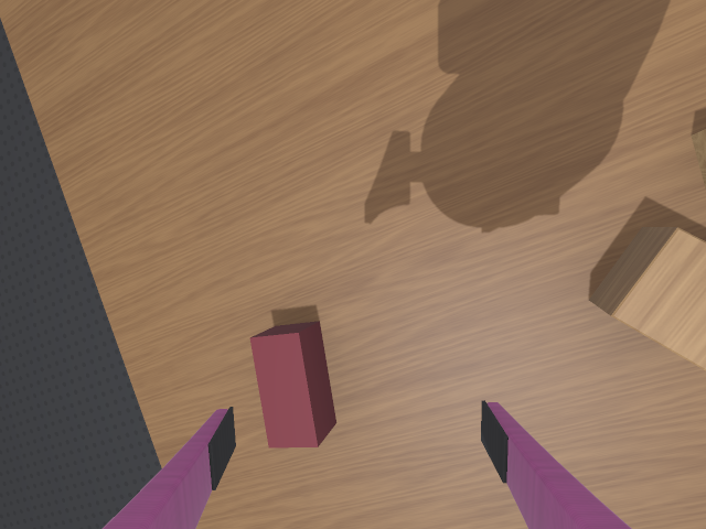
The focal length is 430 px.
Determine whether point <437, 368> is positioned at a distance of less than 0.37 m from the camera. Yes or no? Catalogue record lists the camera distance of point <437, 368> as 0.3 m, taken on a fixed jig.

yes

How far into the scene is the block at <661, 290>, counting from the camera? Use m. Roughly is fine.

roughly 0.21 m

